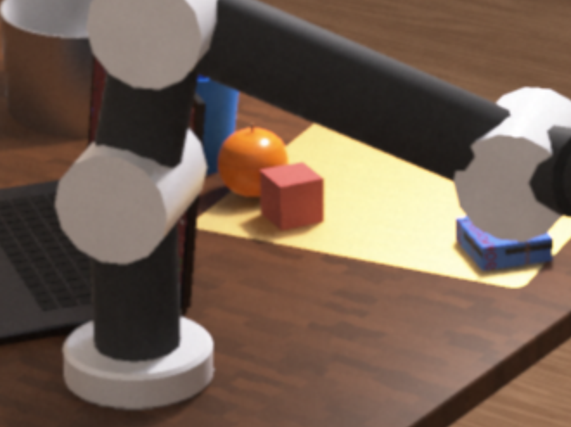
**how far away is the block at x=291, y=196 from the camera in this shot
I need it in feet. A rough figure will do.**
10 ft

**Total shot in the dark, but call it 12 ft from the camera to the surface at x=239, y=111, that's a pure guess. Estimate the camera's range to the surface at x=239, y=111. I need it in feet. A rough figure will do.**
11 ft

